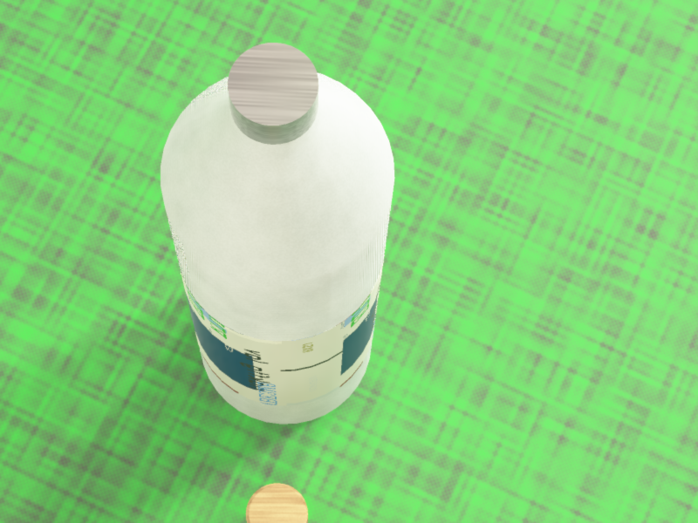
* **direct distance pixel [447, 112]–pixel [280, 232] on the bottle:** 313 millimetres
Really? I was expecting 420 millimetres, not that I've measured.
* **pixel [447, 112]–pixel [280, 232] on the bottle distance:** 313 millimetres
